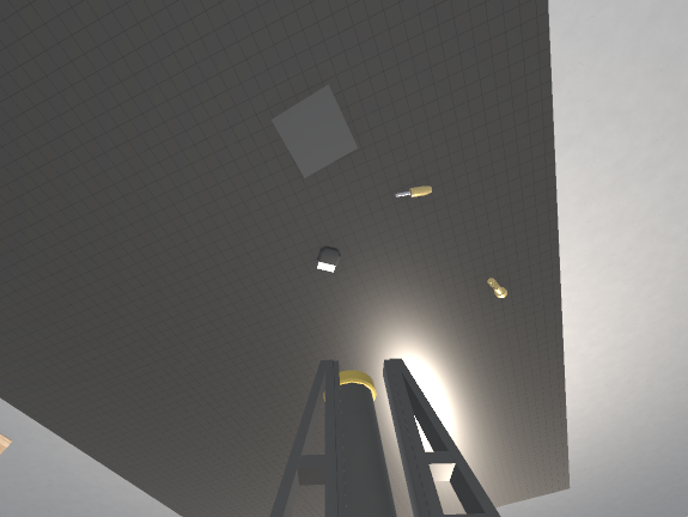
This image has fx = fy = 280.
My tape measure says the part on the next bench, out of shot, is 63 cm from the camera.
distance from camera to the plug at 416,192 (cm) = 33.2
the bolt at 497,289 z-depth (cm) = 40.8
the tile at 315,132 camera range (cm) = 29.8
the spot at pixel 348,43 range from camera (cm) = 26.8
